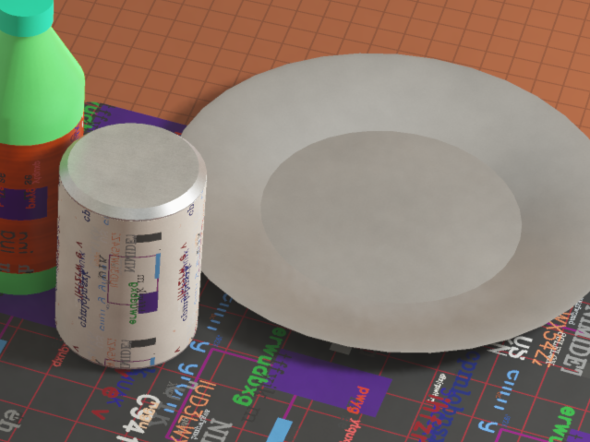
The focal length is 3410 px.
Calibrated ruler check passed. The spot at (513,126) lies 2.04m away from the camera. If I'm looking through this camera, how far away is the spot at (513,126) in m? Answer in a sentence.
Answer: The camera is 2.04m from the spot at (513,126).
